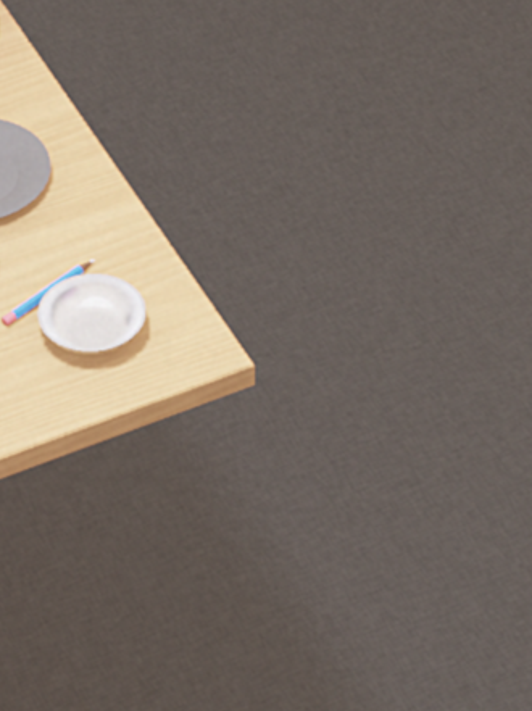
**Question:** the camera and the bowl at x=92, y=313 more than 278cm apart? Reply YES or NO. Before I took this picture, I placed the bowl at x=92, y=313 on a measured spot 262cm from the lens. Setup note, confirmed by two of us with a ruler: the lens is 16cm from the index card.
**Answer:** NO

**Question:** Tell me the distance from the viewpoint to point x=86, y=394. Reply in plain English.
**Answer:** 256cm.

